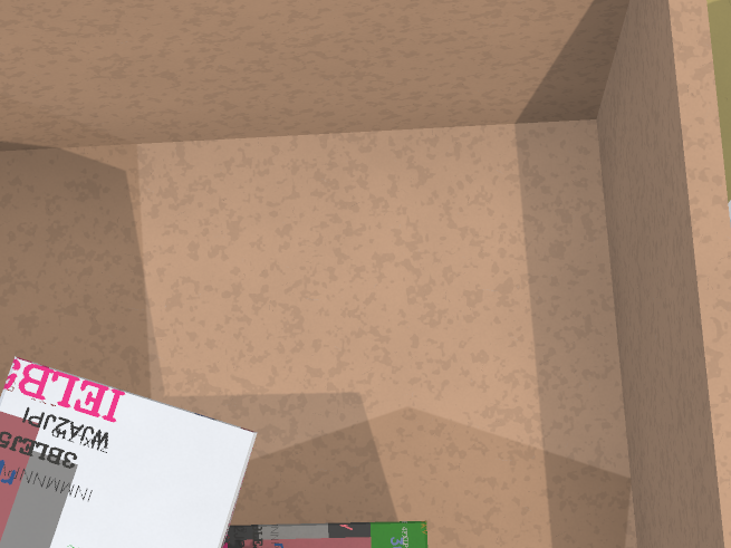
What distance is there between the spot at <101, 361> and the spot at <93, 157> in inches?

2.6 in

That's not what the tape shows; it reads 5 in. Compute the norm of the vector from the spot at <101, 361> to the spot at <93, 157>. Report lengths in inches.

5 in

